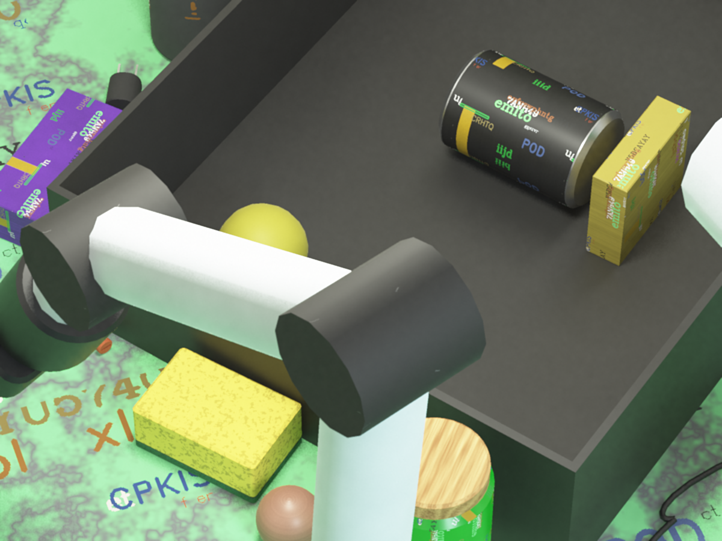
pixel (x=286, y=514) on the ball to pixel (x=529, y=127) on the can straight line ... 34 cm
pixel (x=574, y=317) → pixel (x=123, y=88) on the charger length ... 36 cm
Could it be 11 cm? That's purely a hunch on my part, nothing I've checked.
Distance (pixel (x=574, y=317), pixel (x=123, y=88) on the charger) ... 36 cm
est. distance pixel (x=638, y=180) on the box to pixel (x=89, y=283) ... 56 cm
